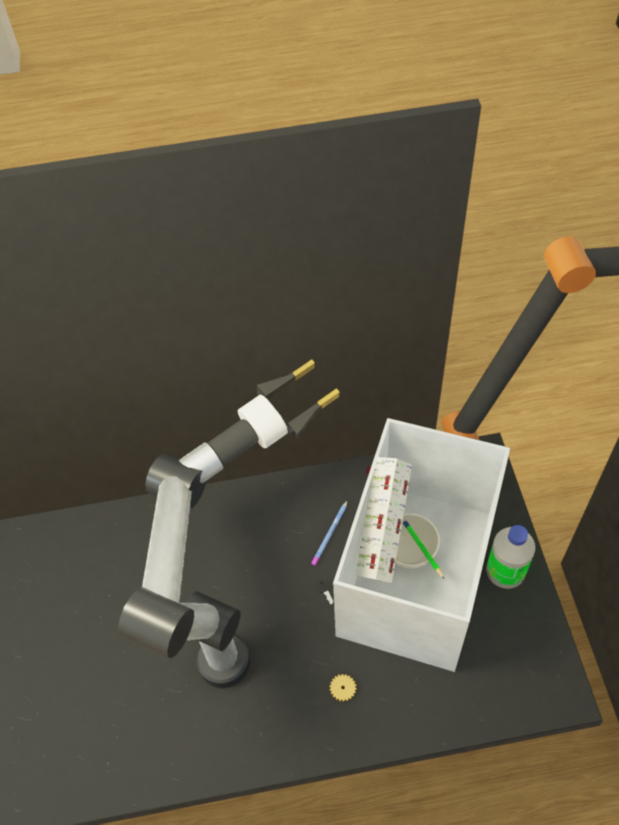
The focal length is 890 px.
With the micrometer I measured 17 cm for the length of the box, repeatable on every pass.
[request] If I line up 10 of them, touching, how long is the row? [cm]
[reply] 170 cm
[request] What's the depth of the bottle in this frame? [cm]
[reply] 130 cm
